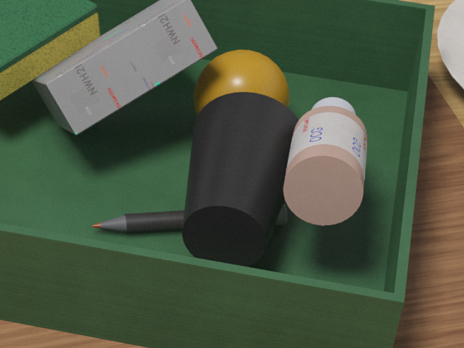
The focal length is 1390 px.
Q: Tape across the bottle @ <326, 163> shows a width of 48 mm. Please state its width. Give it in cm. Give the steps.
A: True span = 4.8 cm, as given
Answer: 4.8 cm
